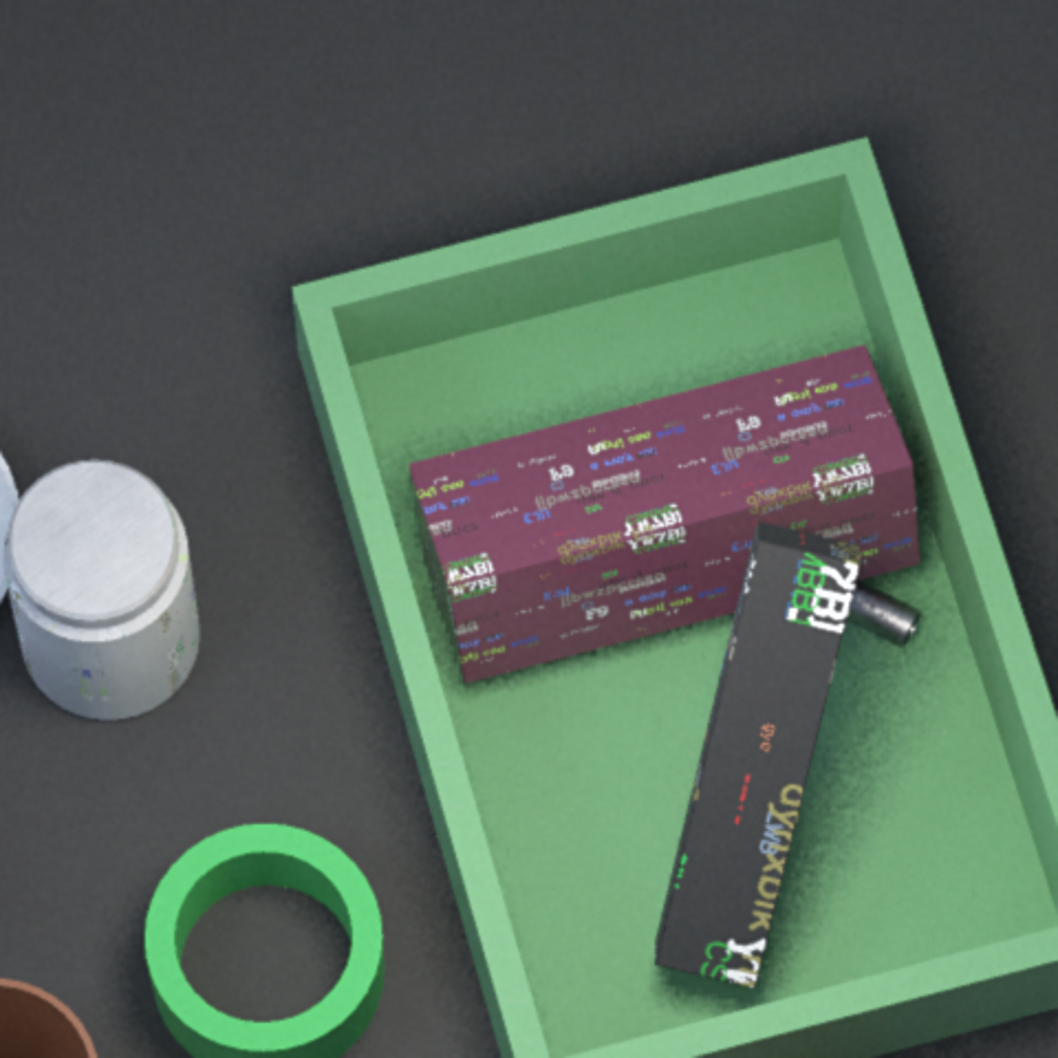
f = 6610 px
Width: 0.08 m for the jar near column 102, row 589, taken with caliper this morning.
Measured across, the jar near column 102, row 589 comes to 0.08 m.
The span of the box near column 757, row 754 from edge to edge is 0.05 m.
